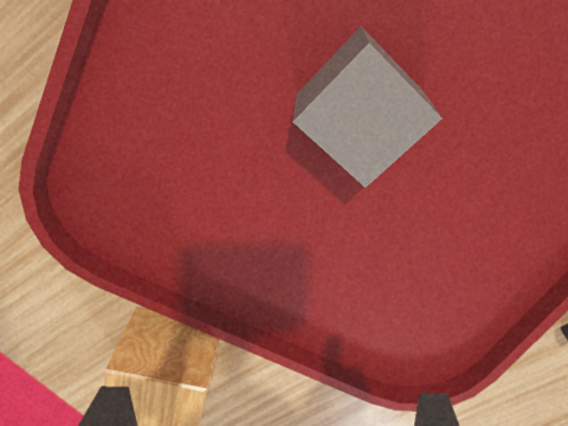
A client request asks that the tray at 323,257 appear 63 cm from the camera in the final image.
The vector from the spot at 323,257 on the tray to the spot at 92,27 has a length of 15.1 cm.
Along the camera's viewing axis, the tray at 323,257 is 26.9 cm out.
